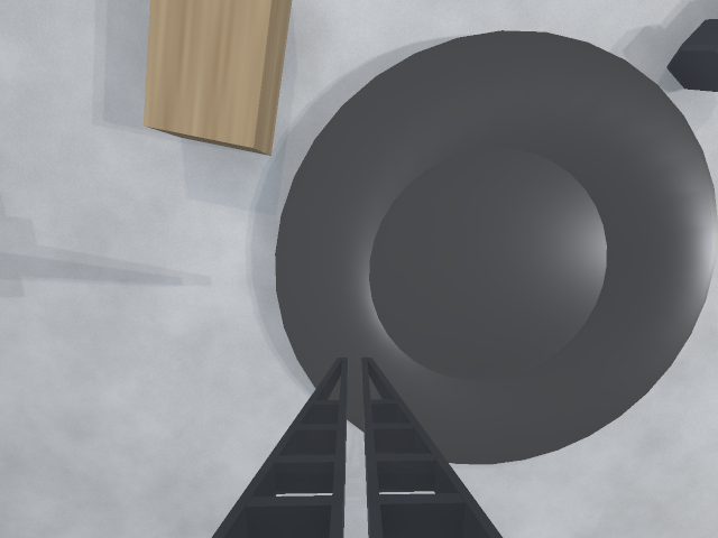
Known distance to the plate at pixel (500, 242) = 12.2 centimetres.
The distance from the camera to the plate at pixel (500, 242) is 12.2 centimetres.
